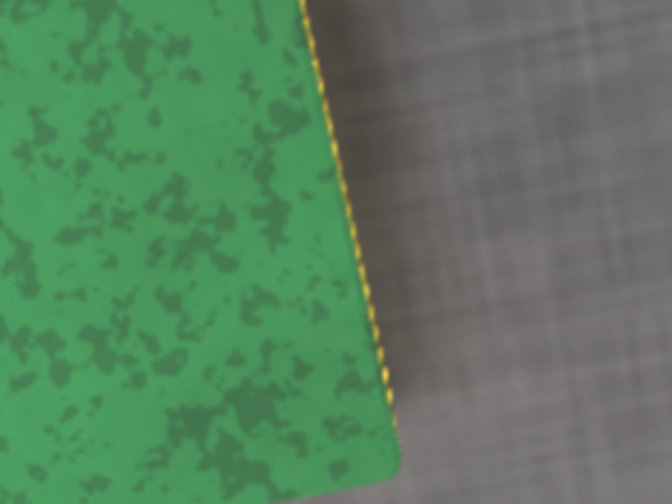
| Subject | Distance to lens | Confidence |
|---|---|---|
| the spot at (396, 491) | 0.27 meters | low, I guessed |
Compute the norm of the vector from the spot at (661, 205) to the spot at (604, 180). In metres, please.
0.01
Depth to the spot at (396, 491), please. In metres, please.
0.234
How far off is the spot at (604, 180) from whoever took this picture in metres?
0.22
